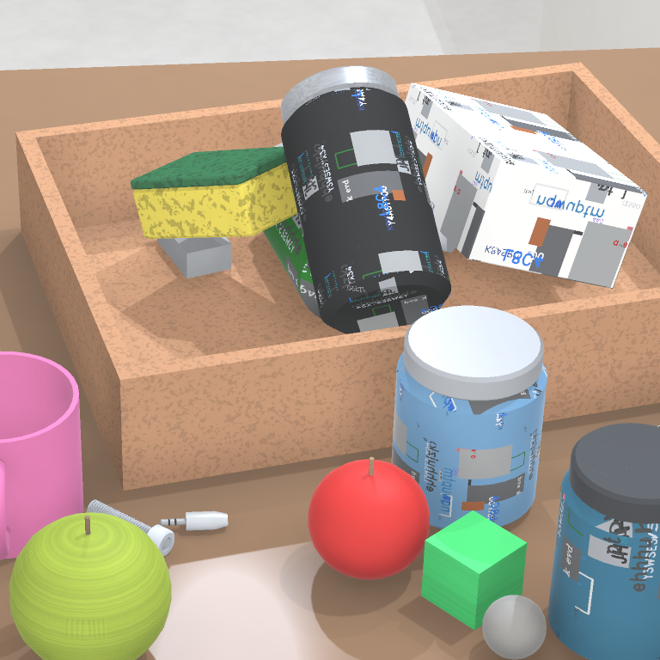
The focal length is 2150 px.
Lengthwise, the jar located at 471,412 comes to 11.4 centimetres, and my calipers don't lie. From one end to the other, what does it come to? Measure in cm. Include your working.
Physical size = 11.4 cm (from the question)
Answer: 11.4 cm
